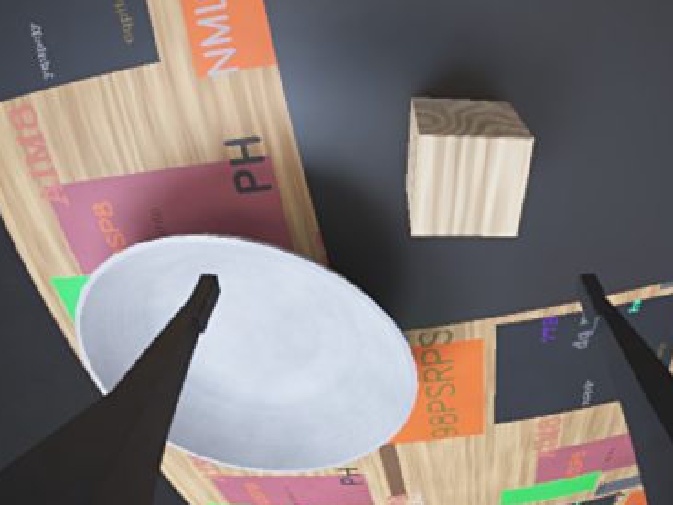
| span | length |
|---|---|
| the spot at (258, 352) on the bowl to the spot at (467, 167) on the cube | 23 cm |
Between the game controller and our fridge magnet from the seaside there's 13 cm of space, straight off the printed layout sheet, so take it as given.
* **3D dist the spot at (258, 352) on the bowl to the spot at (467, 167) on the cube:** 23 cm
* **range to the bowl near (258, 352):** 39 cm
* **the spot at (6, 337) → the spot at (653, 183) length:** 224 cm
